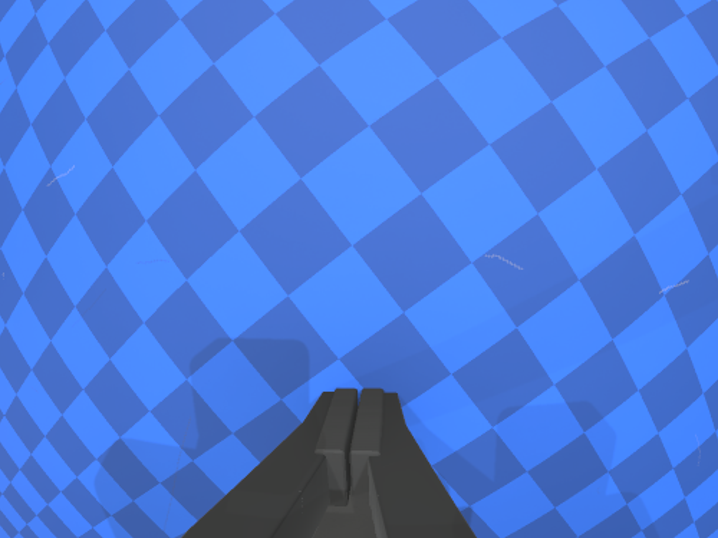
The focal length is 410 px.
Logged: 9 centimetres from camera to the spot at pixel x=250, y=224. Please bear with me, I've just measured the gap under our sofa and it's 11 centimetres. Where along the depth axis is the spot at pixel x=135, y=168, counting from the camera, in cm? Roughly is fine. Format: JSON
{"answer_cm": 9}
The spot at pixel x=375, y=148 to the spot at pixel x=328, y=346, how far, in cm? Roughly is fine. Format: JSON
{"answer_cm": 5}
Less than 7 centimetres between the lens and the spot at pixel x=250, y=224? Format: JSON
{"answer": false}
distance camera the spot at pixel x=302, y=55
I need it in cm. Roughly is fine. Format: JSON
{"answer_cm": 8}
